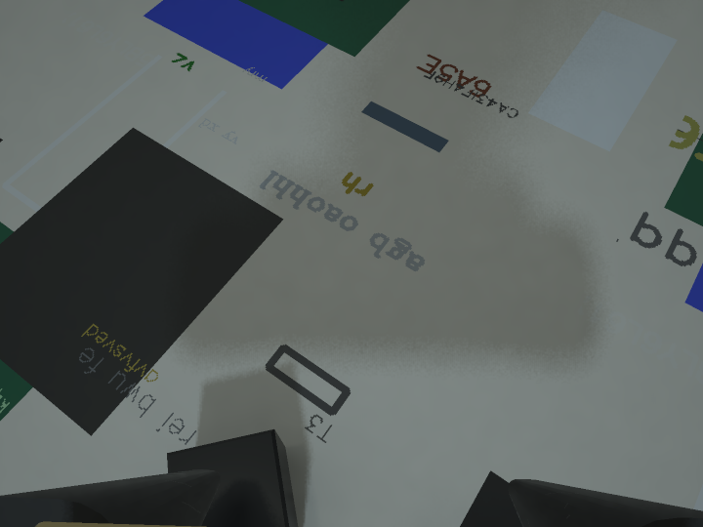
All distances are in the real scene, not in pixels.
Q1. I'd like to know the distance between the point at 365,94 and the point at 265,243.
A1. The distance is about 0.088 m.

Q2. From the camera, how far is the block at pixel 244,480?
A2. The camera is 0.148 m from the block at pixel 244,480.

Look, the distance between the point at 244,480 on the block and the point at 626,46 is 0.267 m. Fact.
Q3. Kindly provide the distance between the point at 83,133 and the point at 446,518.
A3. It comes to 0.221 m.

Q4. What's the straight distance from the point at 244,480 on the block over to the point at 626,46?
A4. From what you told me, 0.267 m.

